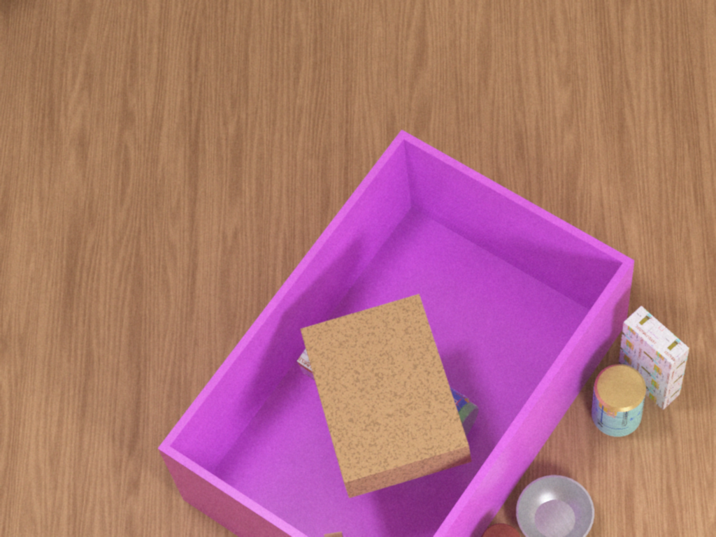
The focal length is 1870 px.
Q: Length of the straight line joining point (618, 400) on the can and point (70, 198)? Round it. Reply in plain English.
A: I get 1 metre.
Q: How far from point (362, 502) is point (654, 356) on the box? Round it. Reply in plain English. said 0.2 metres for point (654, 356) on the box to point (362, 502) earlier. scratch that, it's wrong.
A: 0.5 metres or so.
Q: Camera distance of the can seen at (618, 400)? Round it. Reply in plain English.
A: Roughly 2.7 metres from the viewpoint.
